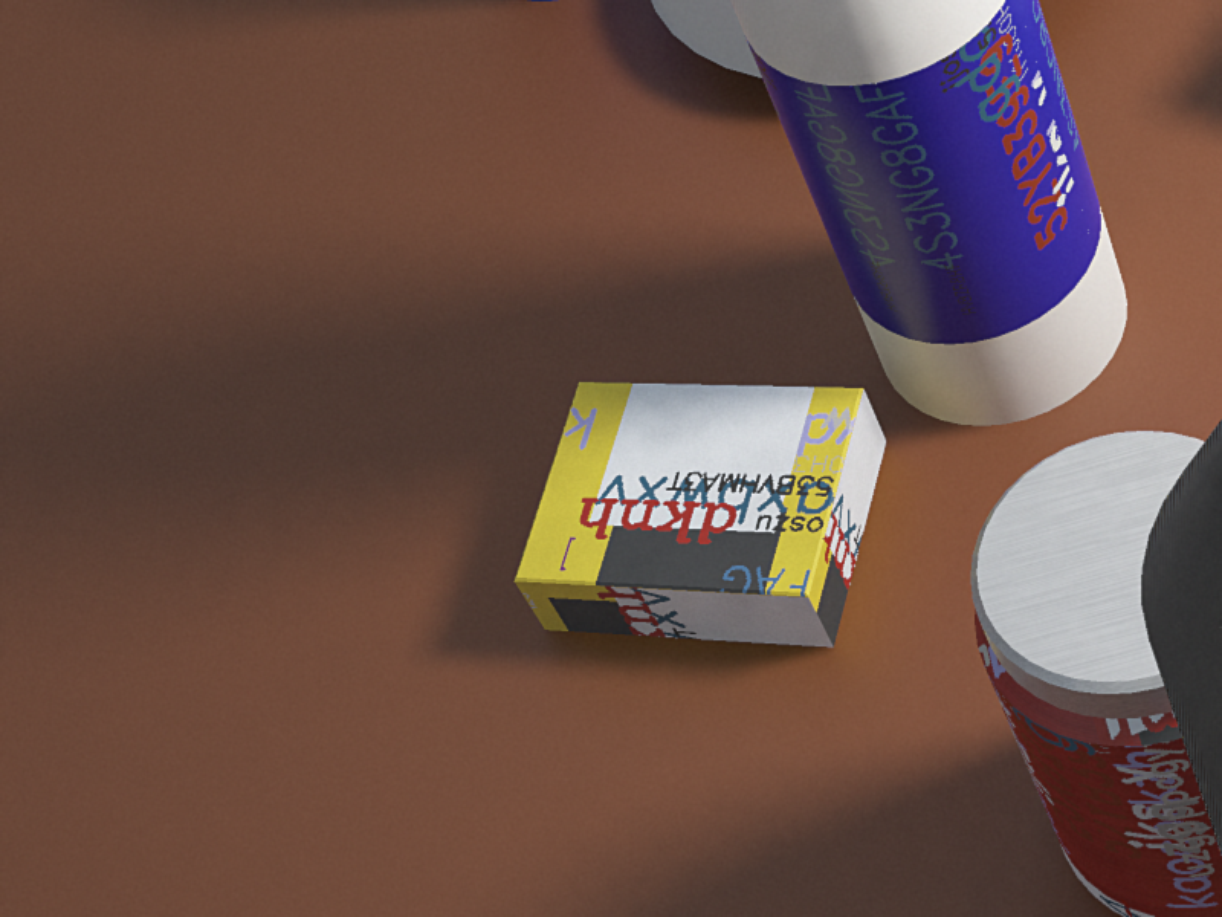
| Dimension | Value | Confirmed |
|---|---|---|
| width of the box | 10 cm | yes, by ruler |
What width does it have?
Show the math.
Real size ≈ 10.0 cm, as given
No estimate is needed, so the answer is 10.0 cm.
